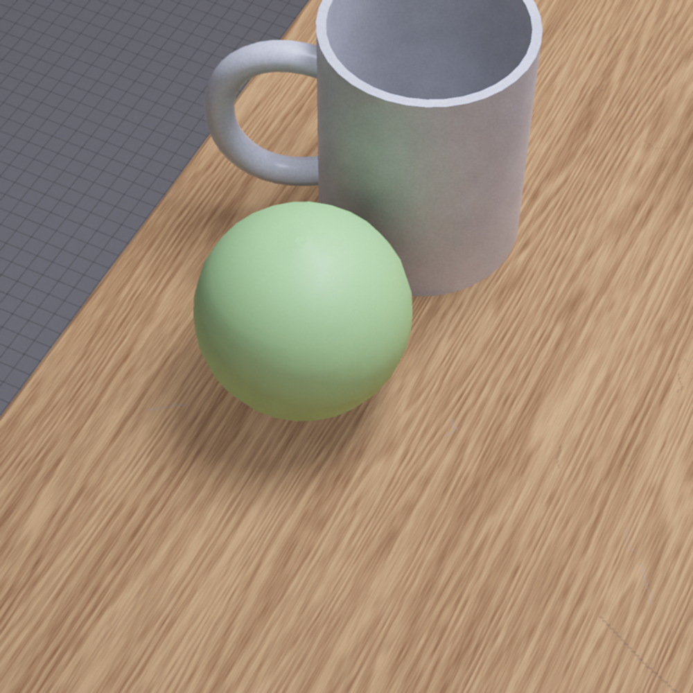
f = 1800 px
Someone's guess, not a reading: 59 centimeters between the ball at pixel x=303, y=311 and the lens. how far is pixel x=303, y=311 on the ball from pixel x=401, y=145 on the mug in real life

Approx. 6.3 centimeters.

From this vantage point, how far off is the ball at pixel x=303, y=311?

Approx. 51.8 centimeters.

